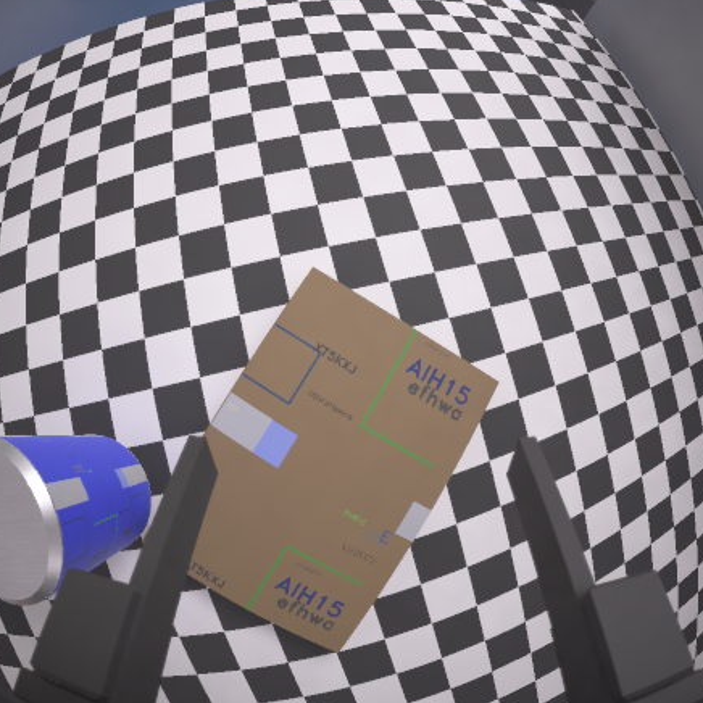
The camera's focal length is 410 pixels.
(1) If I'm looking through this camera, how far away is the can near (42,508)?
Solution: 0.114 m.
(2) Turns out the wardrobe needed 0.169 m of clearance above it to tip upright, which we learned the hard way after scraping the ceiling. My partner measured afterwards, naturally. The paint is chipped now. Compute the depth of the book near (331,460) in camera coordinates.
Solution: 0.224 m.
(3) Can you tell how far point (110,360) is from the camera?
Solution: 0.231 m.
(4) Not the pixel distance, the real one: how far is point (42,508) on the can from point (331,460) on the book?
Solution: 0.152 m.
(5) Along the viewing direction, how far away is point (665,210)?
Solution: 0.309 m.
